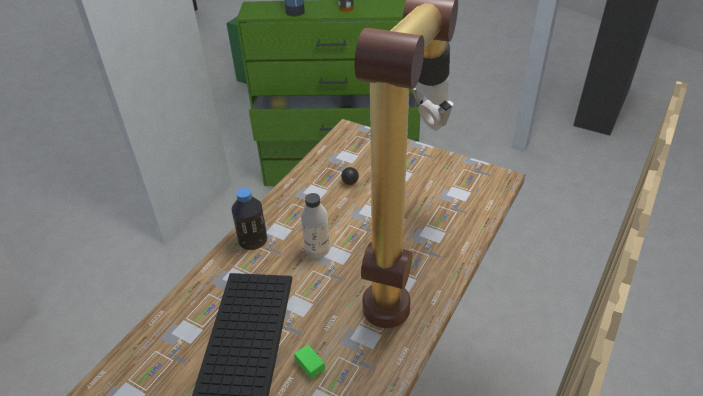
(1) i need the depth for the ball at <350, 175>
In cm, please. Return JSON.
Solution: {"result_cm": 140.7}
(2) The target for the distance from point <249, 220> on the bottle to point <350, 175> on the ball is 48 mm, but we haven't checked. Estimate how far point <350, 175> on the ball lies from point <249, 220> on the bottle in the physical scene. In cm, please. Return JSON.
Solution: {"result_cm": 29.3}
